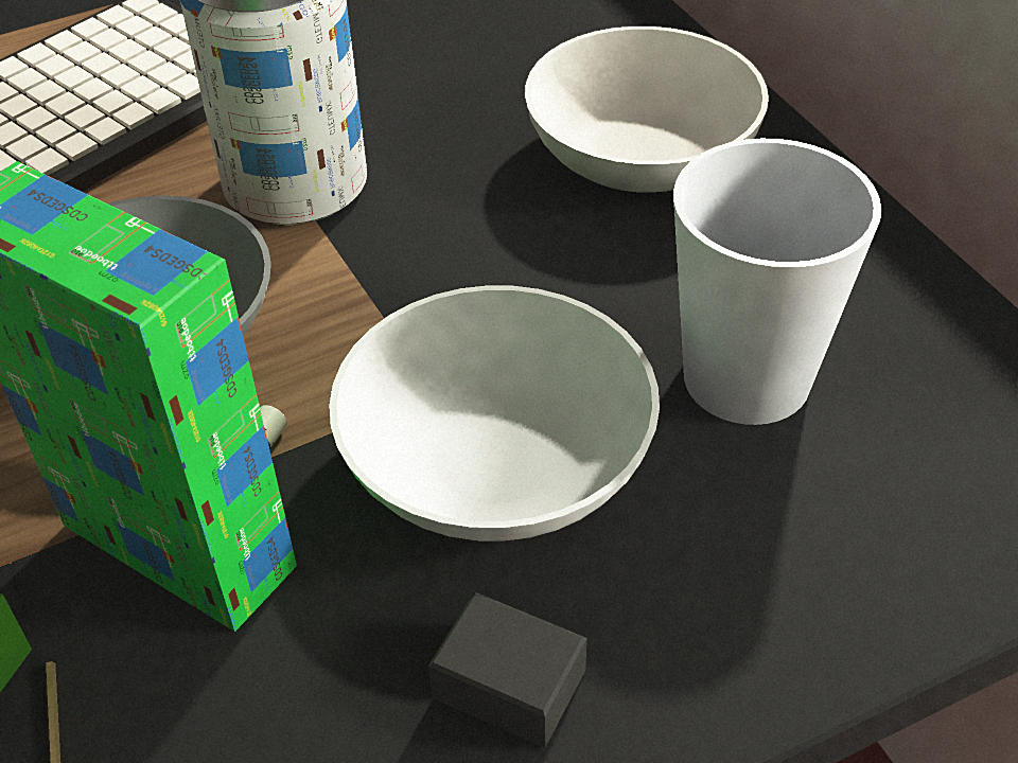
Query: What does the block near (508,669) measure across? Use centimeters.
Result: That'd be about 5.1cm.
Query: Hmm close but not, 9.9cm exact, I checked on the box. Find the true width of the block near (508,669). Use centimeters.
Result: 9.9cm, as you mentioned.
